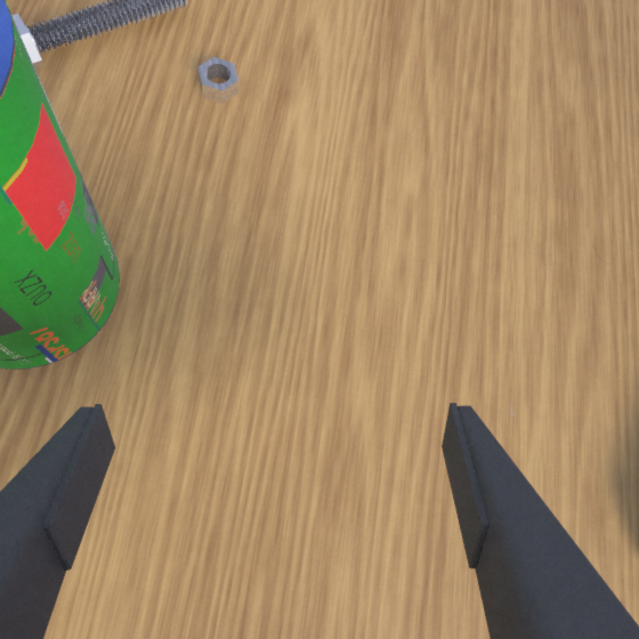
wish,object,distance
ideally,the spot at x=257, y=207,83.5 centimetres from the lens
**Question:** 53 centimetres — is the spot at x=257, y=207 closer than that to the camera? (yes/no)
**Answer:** Yes

